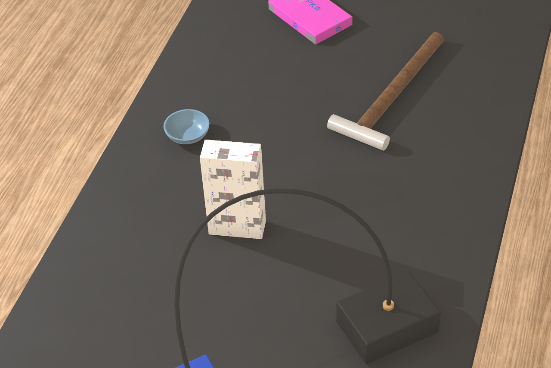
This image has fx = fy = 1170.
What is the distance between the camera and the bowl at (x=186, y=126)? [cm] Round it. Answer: 208 centimeters
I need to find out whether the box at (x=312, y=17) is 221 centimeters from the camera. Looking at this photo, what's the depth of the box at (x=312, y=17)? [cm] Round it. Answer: 225 centimeters
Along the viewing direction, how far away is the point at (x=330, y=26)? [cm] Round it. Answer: 223 centimeters
